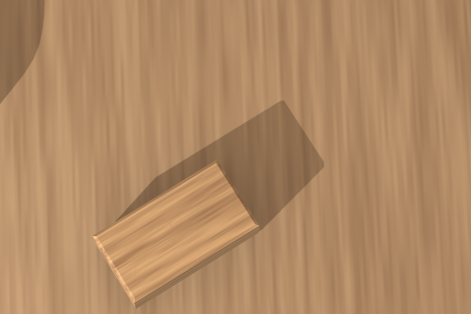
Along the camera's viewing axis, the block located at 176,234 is 92.9cm out.
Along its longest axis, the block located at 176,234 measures 6.8cm.
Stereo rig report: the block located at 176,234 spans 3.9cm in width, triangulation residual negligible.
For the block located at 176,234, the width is 3.9cm.
